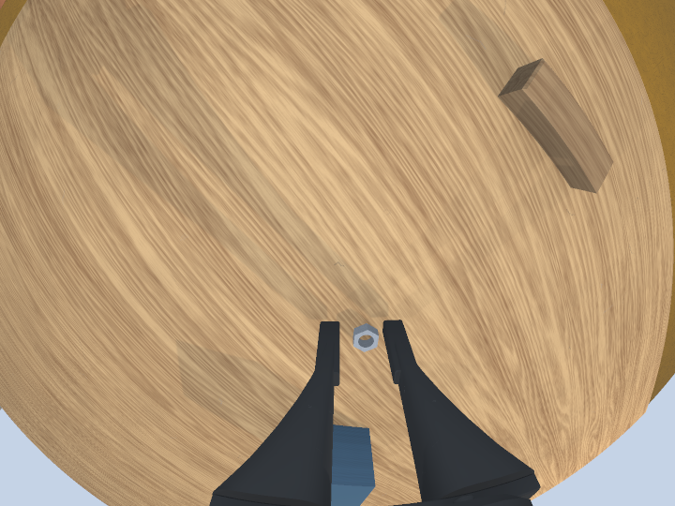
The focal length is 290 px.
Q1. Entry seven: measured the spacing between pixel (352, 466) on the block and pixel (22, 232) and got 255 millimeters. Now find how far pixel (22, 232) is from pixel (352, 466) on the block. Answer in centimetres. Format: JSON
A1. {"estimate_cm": 25.5}

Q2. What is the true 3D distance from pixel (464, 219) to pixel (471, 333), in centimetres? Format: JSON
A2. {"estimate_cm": 5.8}

